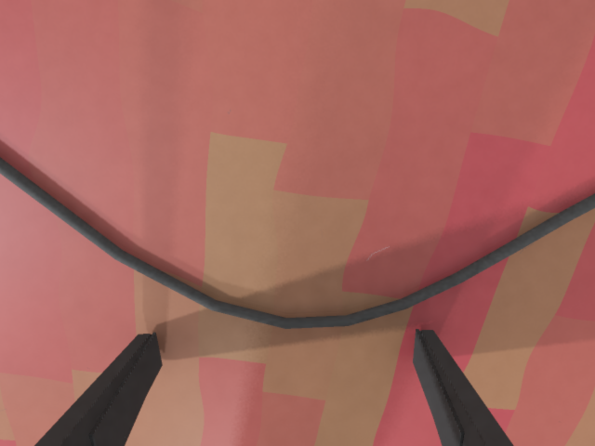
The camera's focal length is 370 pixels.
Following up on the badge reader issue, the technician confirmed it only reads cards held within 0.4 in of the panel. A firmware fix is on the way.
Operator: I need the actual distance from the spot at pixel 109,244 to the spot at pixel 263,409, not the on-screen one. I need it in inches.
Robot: 3.2 in.
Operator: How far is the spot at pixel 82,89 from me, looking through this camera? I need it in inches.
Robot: 4 in.
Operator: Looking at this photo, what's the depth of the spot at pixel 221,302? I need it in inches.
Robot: 4.8 in.
